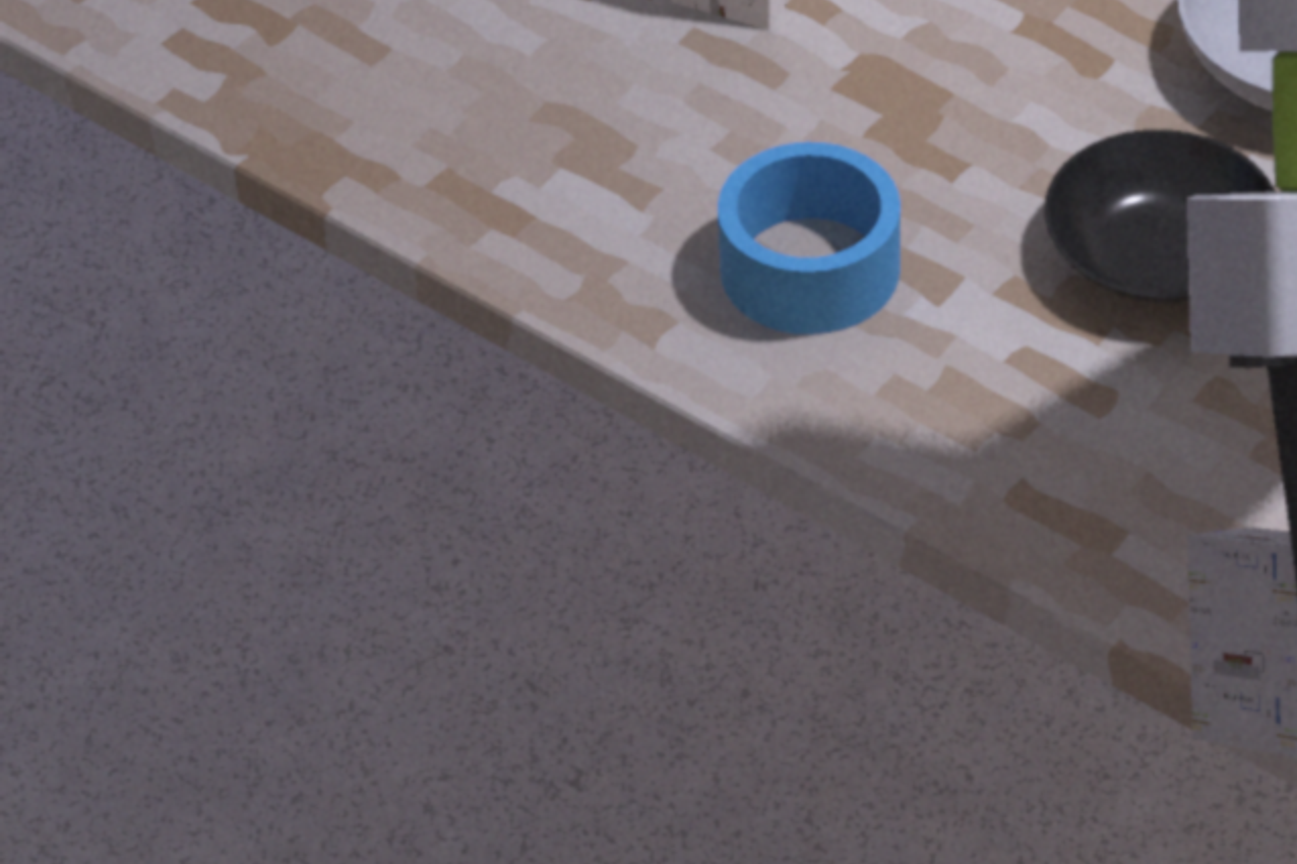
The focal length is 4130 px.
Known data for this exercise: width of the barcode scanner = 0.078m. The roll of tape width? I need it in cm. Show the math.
Depth ≈ 214.8 cm
Endpoints: (720, 238), (899, 238)
Apparent span = 899 − 720 = 179 px
Physical span = depth × apparent span ÷ focal length = 214.8 × 179 ÷ 4130 = 9.3 cm
